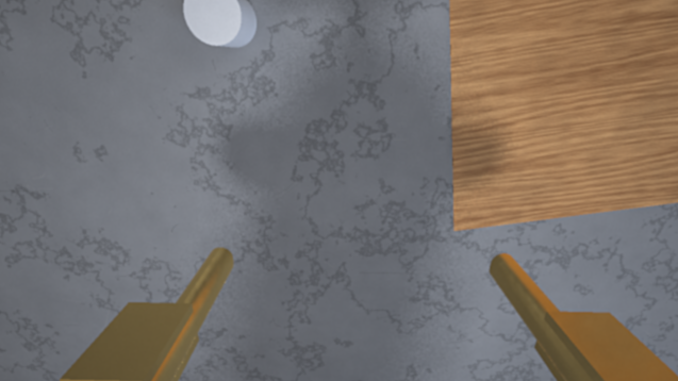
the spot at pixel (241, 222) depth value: 244 mm
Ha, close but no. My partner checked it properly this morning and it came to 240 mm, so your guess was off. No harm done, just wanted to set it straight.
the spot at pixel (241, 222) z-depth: 240 mm
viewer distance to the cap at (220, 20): 159 mm
